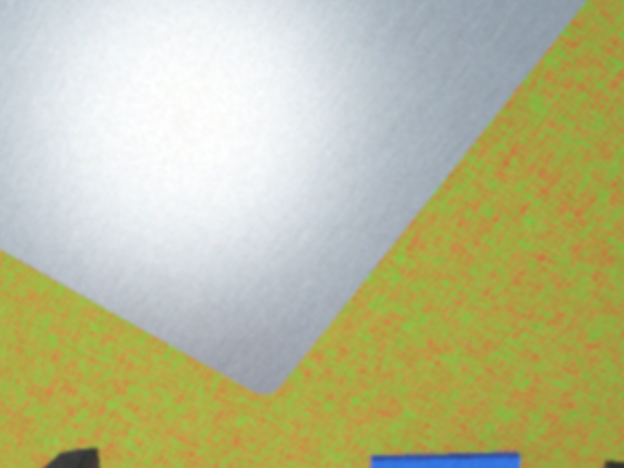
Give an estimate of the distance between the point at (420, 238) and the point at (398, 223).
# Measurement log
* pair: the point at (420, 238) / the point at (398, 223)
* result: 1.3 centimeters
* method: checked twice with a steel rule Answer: 1.3 centimeters
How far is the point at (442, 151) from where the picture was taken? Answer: about 28.6 centimeters
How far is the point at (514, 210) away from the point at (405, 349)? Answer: about 8.3 centimeters
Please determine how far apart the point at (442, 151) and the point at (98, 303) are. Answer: about 17.1 centimeters
